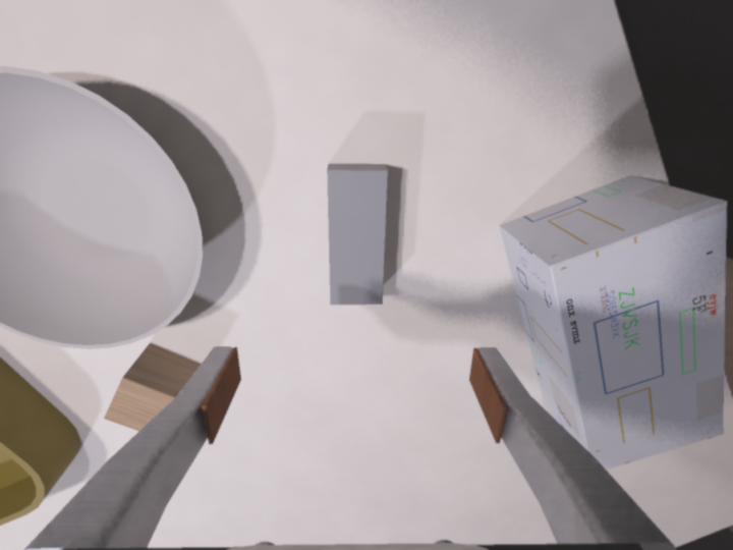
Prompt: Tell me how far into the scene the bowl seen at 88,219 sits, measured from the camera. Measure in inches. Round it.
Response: 10

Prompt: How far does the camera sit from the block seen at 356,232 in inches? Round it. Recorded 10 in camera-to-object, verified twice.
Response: 10

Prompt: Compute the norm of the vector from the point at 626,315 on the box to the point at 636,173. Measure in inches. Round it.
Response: 4

